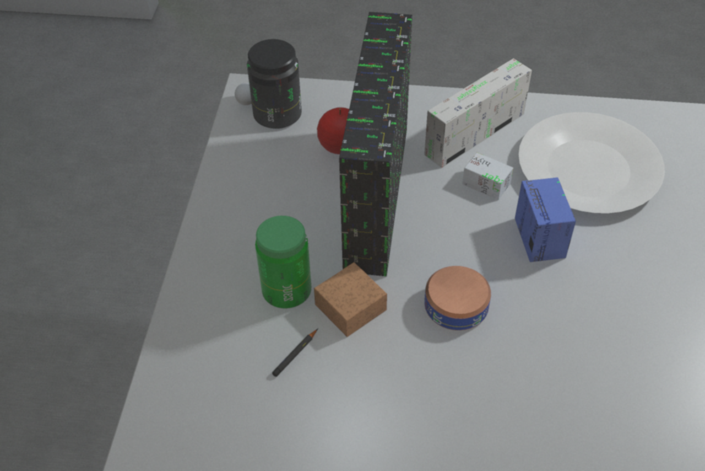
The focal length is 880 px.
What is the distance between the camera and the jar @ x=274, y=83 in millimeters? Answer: 1318 millimetres
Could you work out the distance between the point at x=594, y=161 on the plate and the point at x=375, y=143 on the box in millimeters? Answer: 438 millimetres
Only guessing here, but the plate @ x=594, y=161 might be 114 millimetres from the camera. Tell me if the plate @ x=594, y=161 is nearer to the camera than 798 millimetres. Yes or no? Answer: no
